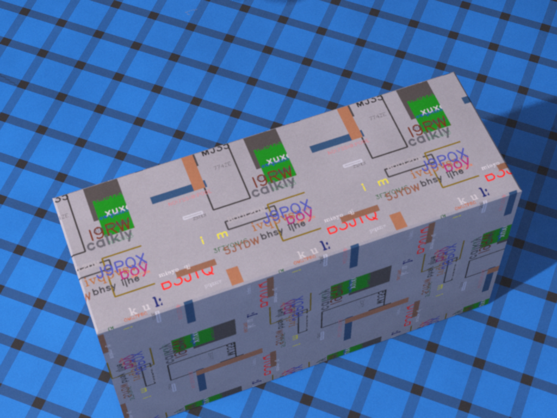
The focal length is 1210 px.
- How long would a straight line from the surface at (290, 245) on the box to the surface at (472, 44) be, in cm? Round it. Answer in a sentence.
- The 3D distance between the surface at (290, 245) on the box and the surface at (472, 44) comes to 21 cm.
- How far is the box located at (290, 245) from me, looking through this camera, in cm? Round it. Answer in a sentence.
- The distance from the camera to the box located at (290, 245) is 43 cm.
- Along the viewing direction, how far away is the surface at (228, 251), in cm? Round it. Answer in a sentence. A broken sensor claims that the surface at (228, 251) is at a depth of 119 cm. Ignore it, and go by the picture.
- The surface at (228, 251) is at a depth of 43 cm.
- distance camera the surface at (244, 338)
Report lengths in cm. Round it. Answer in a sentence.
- The camera is separated from the surface at (244, 338) by 46 cm.
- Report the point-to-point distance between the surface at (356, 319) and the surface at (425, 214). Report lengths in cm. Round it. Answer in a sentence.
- A string stretched from the surface at (356, 319) to the surface at (425, 214) would measure 7 cm.
